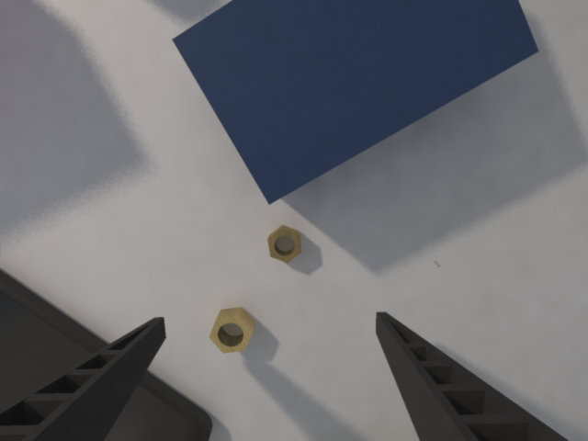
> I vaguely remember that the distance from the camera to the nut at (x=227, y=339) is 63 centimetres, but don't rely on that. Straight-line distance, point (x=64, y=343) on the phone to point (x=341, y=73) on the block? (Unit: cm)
About 15.1 centimetres, straight-line.
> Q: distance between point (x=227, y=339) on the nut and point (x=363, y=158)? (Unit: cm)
That's roughly 9.6 centimetres.
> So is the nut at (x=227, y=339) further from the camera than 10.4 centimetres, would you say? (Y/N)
Y
